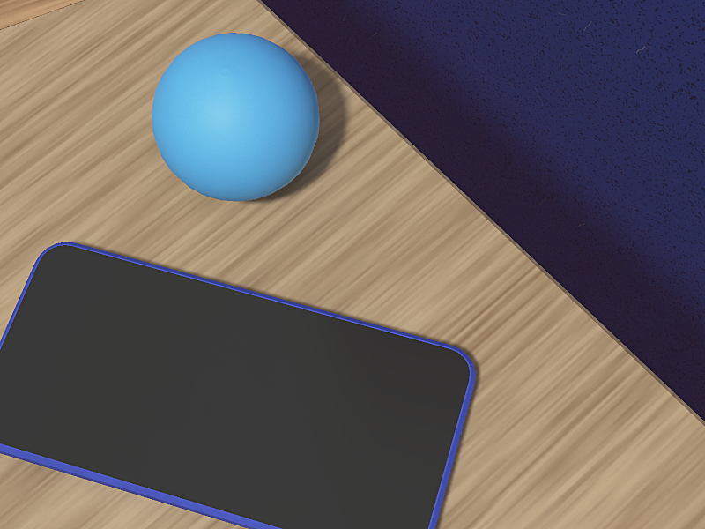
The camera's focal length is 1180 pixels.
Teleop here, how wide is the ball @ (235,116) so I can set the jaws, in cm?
5.5 centimetres.
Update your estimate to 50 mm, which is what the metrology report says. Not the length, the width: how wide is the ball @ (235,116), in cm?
5 centimetres.
